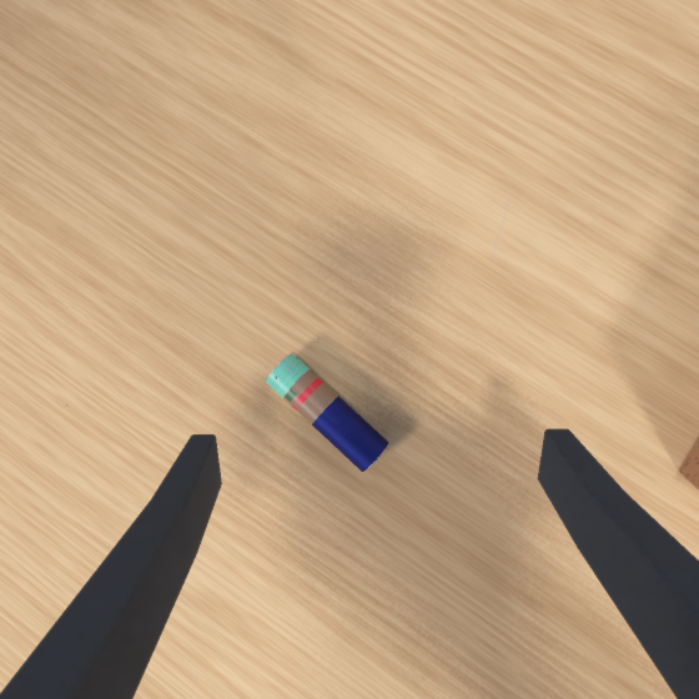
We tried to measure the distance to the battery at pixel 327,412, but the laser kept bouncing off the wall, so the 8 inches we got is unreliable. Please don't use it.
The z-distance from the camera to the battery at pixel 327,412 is 10 inches.
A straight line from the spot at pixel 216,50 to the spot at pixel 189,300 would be 5 inches long.
